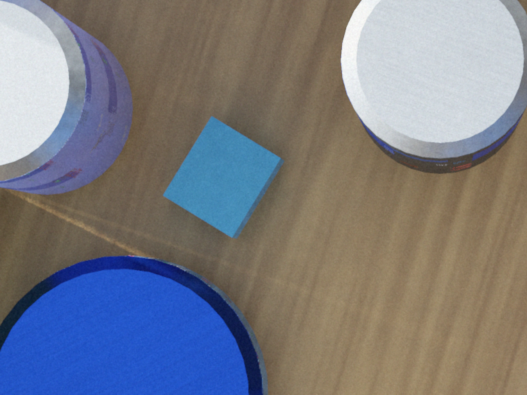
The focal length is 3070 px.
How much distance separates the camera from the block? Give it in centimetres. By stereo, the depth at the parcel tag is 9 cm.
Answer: 93.3 cm or so.
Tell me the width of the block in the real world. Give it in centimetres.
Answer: Close to 2.6 cm.
